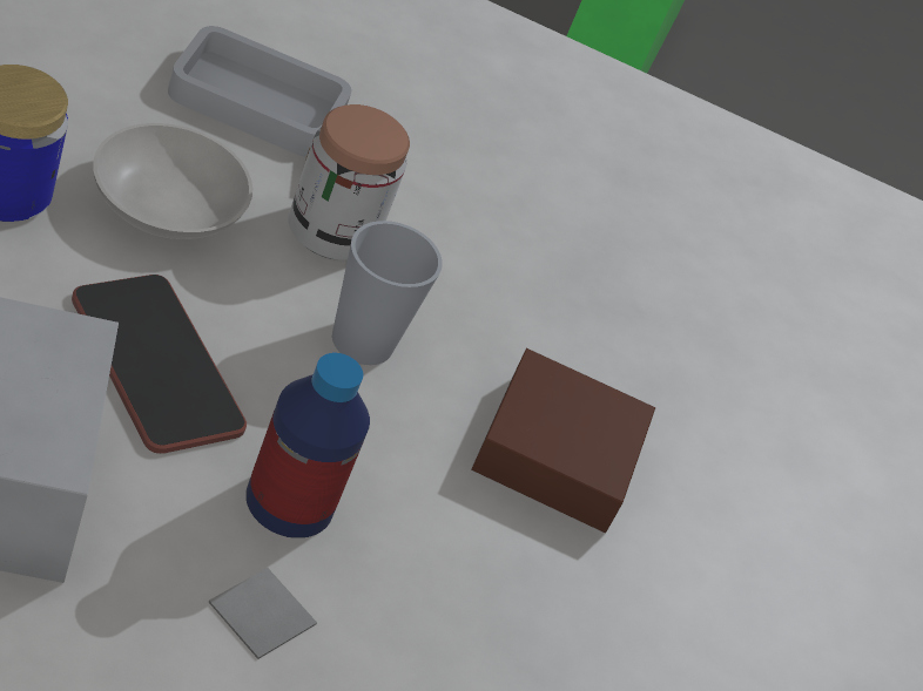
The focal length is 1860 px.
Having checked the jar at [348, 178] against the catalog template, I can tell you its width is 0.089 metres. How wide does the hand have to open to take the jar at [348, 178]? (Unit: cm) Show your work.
Real size ≈ 8.9 cm (from the question)
No estimate is needed, so the answer is 8.9 cm.
